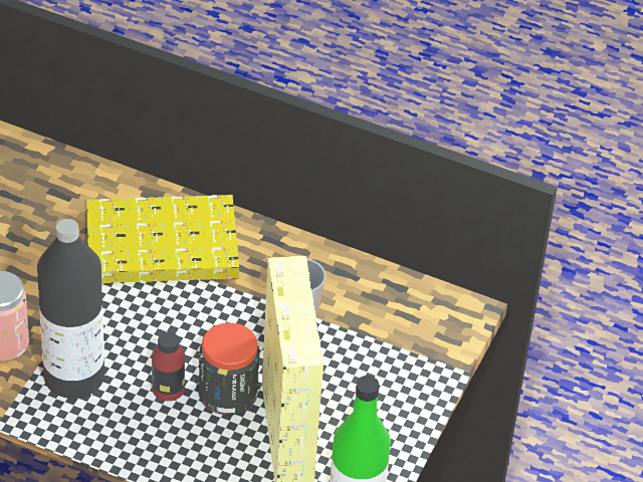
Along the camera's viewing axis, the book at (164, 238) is 3.4 metres out.
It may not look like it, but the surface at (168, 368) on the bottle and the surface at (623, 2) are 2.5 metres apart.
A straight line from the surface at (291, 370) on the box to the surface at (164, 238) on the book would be 0.5 metres long.
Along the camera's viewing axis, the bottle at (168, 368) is 3.2 metres out.
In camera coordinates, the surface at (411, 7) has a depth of 5.3 metres.
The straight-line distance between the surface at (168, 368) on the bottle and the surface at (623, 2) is 2.5 metres.
